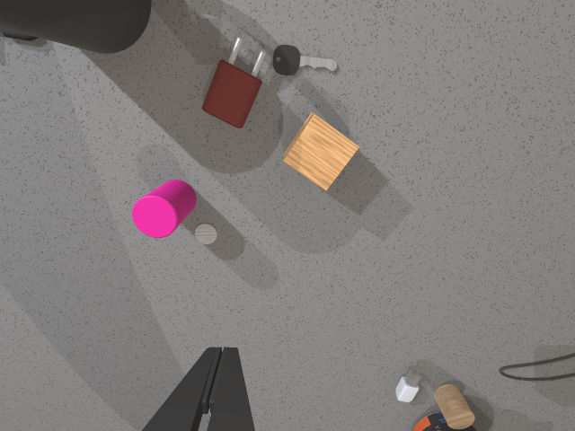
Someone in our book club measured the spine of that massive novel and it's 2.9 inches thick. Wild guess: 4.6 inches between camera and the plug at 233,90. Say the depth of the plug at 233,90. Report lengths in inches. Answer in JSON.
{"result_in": 9}
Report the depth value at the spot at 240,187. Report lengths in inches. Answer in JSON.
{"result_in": 10.8}
